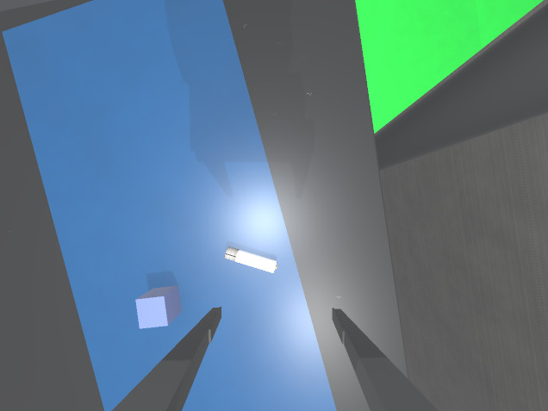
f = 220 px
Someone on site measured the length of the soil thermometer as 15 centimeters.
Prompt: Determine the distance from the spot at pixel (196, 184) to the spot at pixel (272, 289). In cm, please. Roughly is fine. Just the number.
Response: 12

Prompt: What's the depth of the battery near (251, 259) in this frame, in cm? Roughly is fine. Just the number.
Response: 19

